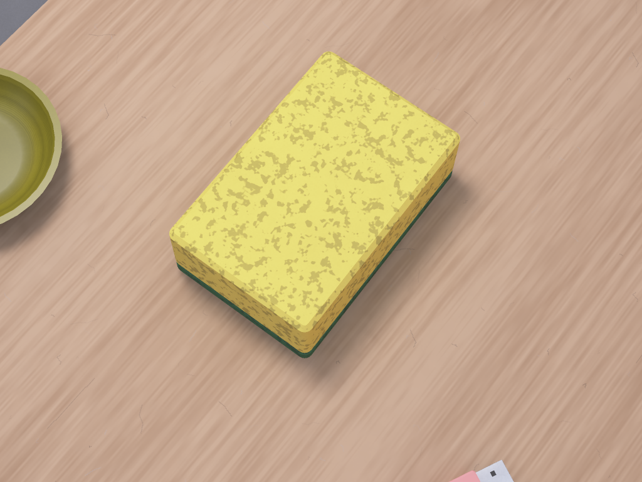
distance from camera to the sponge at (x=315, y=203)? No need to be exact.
Around 48 cm.

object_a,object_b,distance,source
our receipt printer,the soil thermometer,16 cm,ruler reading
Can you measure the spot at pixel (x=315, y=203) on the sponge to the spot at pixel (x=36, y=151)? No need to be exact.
Around 13 cm.

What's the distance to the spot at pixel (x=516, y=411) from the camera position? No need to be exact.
Around 48 cm.

